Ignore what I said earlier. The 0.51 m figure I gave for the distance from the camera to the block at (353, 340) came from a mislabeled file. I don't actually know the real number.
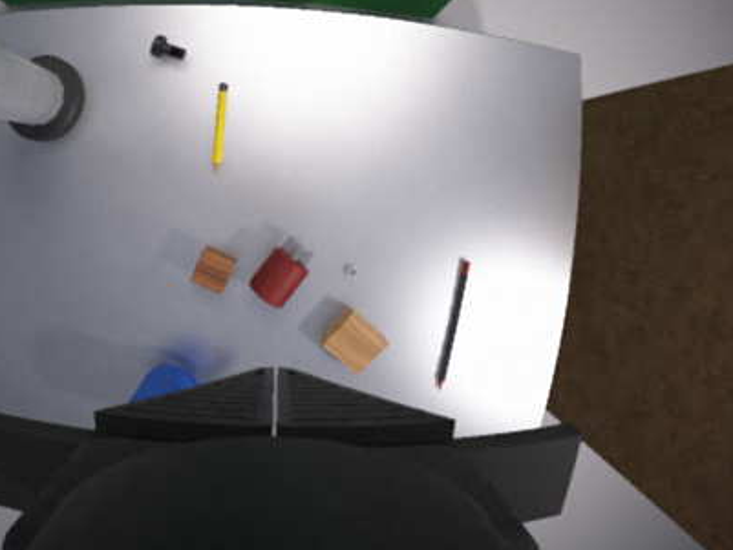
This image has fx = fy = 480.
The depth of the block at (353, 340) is 0.47 m.
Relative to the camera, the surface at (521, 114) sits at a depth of 0.48 m.
